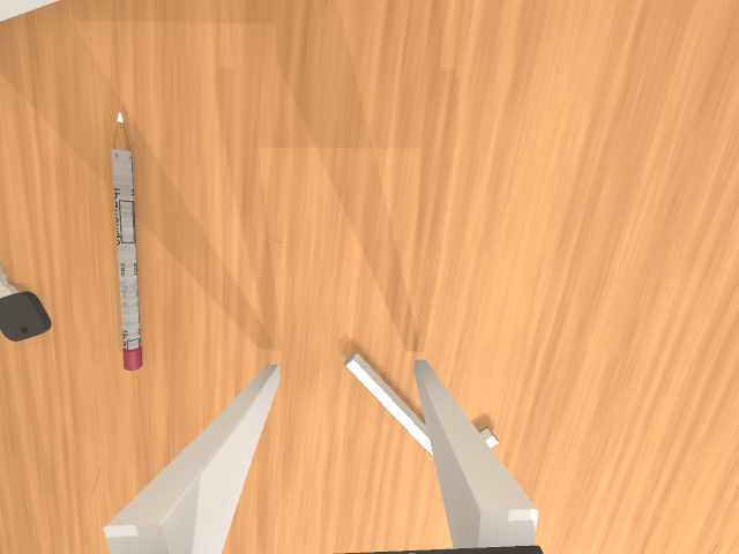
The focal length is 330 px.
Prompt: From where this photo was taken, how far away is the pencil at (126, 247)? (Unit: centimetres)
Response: about 14.2 centimetres

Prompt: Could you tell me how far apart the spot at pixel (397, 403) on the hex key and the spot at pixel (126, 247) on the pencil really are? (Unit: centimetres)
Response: about 14.1 centimetres

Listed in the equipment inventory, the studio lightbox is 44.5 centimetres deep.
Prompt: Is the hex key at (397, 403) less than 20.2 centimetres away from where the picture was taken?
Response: yes

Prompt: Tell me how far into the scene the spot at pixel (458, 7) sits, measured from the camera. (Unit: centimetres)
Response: about 12.6 centimetres

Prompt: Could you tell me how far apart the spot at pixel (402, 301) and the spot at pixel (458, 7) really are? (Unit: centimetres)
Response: about 12 centimetres

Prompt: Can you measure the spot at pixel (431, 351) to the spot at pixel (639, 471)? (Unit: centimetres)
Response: about 13.3 centimetres

